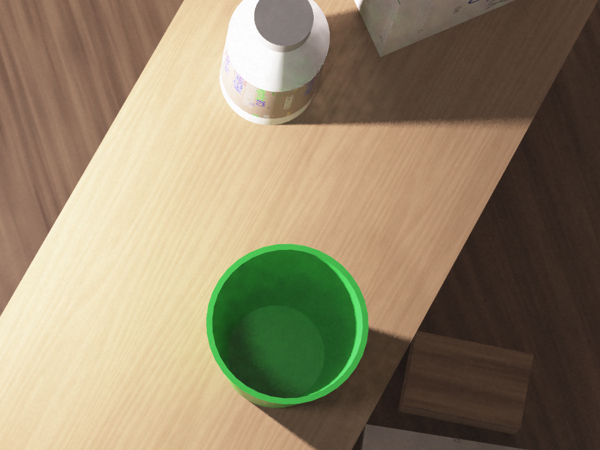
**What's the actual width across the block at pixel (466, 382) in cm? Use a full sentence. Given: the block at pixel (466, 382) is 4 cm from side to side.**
In reality, the block at pixel (466, 382) is 4 cm wide.

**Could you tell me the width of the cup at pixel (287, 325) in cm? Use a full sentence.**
The cup at pixel (287, 325) has a width of 6 cm.

